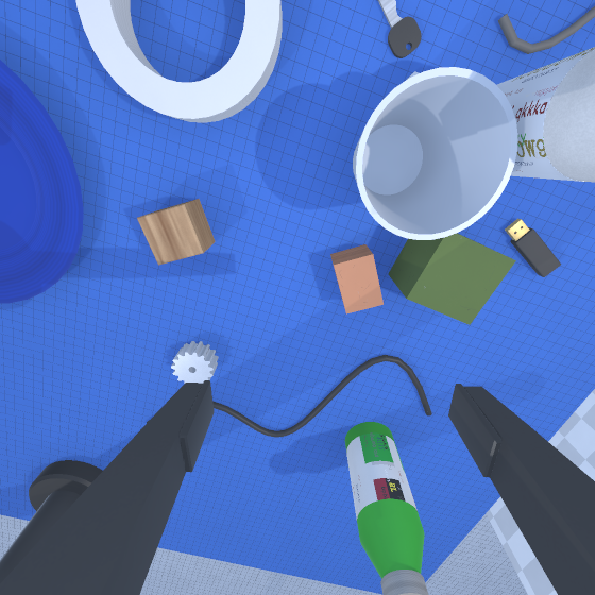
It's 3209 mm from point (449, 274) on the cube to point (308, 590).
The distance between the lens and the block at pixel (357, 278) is 303 mm.
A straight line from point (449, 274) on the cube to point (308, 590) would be 3209 mm long.
